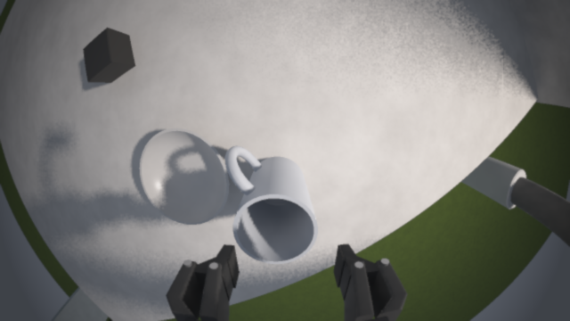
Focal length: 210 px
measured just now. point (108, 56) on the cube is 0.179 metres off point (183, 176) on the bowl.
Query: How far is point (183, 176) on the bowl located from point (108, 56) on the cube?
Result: 0.179 metres.
